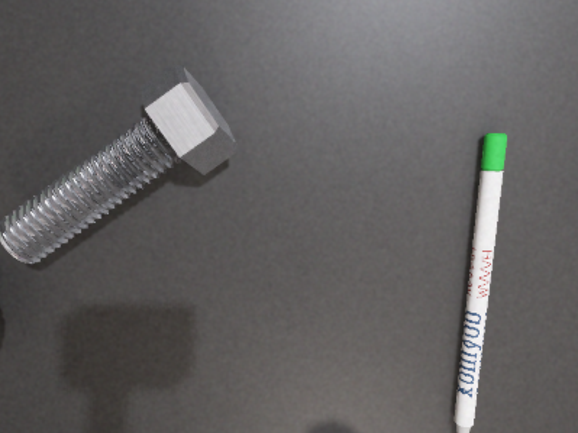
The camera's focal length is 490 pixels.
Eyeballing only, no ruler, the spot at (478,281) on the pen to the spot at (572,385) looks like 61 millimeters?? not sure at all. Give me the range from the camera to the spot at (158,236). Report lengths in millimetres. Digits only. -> 196
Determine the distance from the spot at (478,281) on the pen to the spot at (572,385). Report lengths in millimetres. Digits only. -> 71
